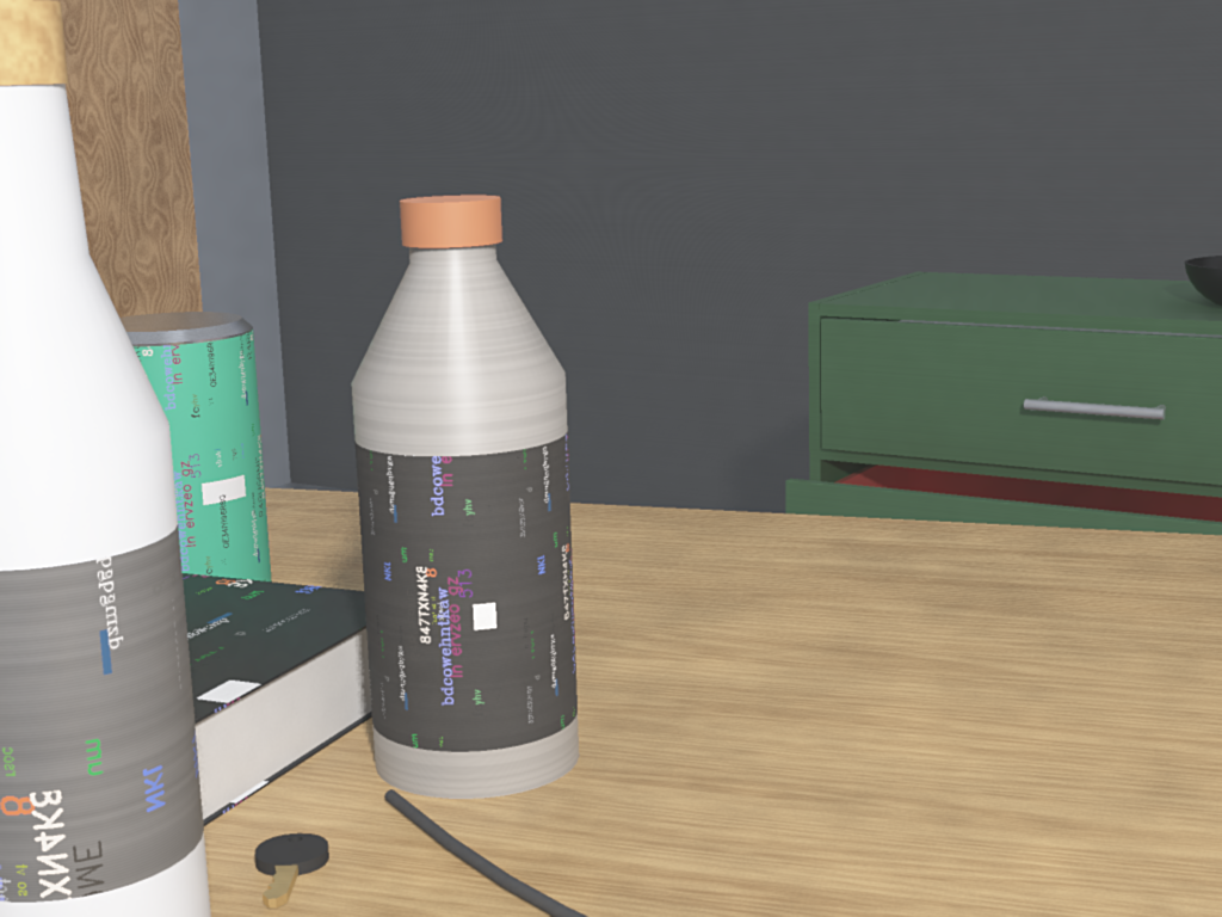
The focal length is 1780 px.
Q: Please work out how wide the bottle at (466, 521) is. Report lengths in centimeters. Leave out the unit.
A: 6.3
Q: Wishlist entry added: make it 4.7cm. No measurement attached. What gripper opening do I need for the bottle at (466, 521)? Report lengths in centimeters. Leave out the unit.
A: 6.3
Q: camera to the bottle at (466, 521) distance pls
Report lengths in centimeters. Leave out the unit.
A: 51.9
